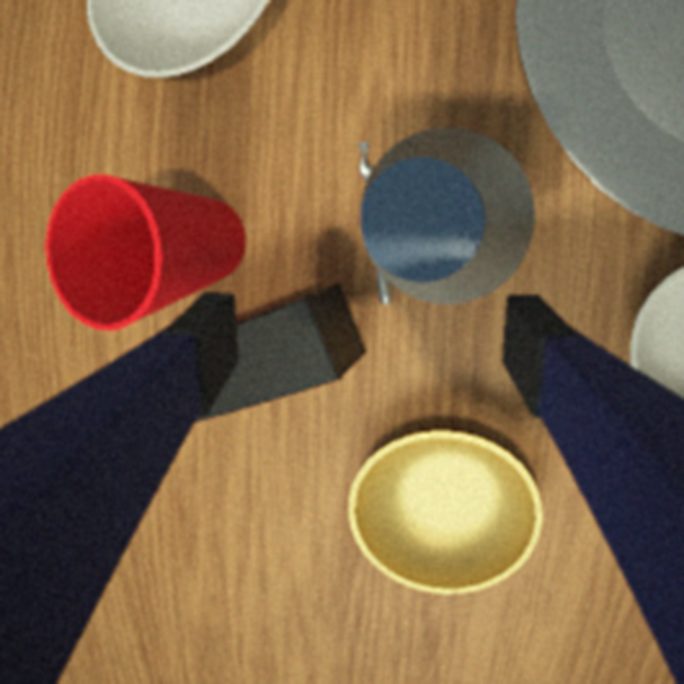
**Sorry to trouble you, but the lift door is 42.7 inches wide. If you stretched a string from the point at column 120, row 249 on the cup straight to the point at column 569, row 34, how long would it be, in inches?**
11 inches

